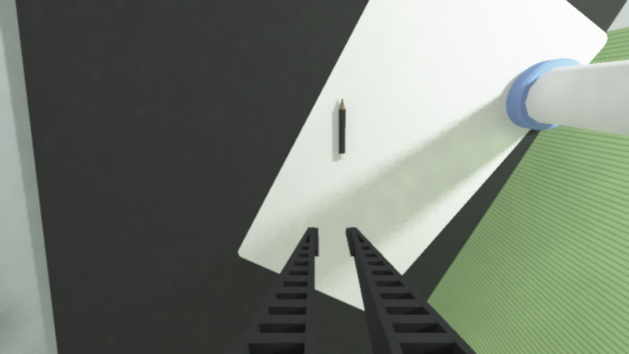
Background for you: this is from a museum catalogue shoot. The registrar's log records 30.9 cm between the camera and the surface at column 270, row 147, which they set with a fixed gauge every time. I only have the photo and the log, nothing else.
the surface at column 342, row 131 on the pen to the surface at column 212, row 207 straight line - 22.5 cm.
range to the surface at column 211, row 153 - 31.3 cm.
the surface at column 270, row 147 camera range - 30.9 cm.
